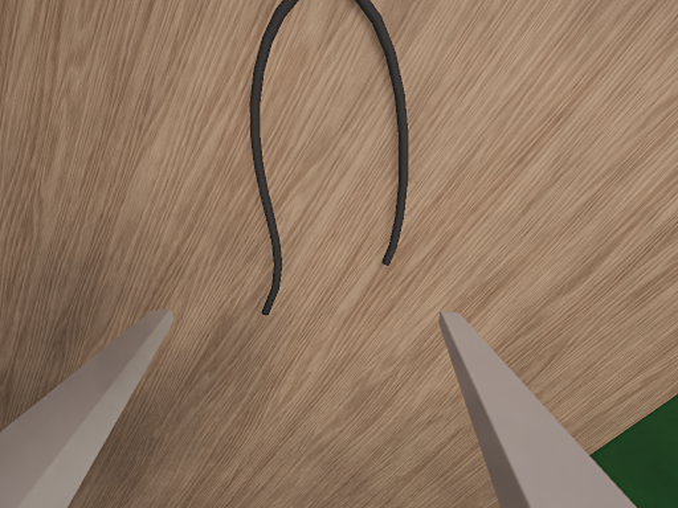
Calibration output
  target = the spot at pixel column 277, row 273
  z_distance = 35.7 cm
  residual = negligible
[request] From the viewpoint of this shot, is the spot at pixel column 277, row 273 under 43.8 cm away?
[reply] yep
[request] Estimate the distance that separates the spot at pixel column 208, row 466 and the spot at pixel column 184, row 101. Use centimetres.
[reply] about 46.4 cm
